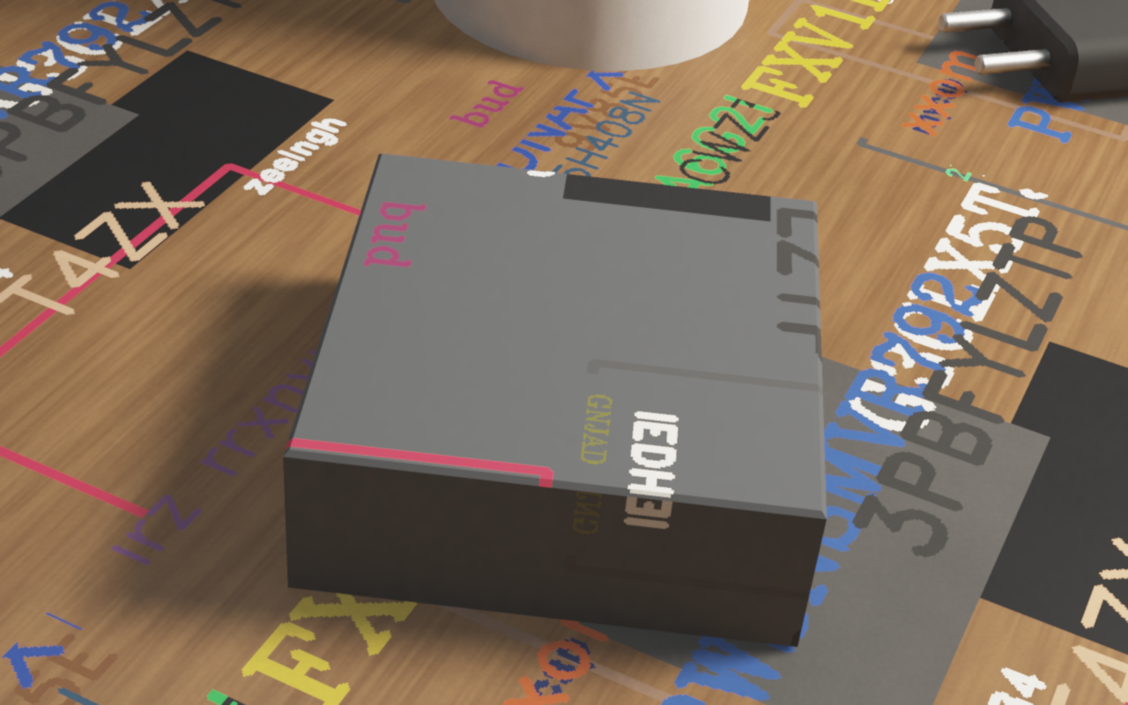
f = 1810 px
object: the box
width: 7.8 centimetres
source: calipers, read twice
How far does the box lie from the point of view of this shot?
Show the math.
Actual size ≈ 7.8 cm (your figure)
Opposite edges: (312, 366), (823, 426)
Size in pixels = √((823 - 312)² + (426 - 366)²) = 515 px
Distance from the camera = focal length · actual size / size in pixels = 1810 · 7.8 / 515 = 27.4 cm
